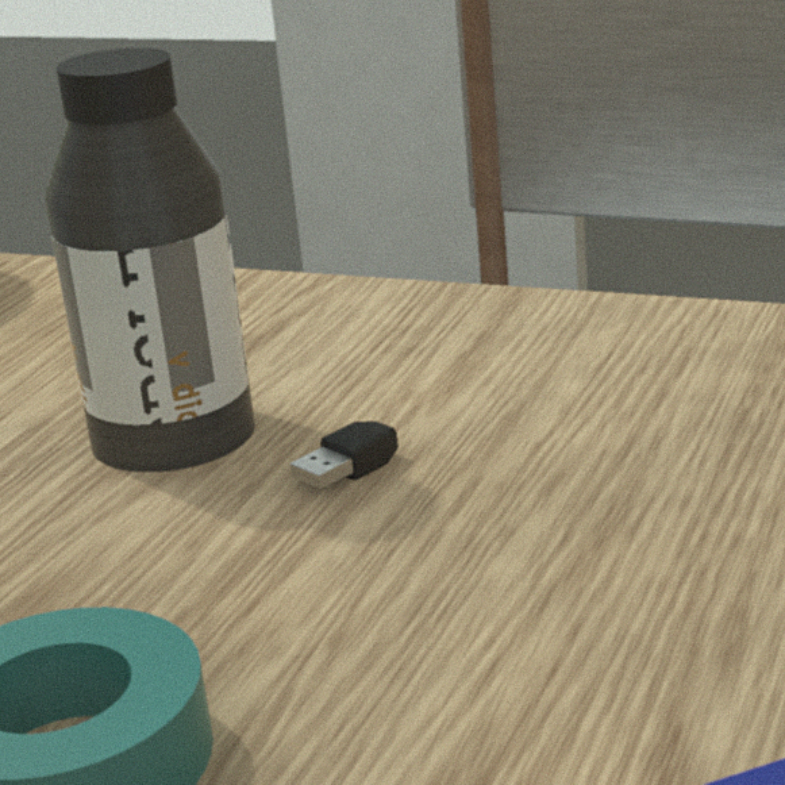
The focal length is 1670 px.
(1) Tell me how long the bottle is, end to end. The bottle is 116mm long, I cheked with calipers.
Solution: 116mm.
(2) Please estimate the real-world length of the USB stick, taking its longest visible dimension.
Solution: 31mm.
